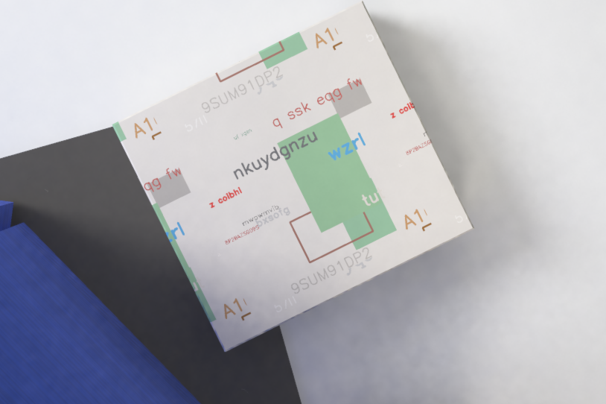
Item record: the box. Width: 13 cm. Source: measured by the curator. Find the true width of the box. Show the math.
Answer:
Real size ≈ 13.0 cm (from the question)
There's nothing to calculate: the width is 13.0 cm.
